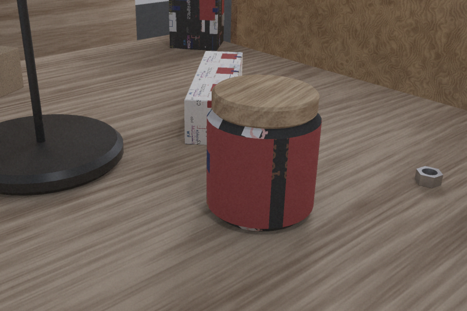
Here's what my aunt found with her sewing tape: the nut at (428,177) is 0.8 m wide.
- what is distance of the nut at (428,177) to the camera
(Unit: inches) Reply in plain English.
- Estimated at 18.3 inches.
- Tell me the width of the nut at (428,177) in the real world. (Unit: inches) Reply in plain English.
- It looks closer to 0.8 inches, so I'd double-check that 0.8 m.
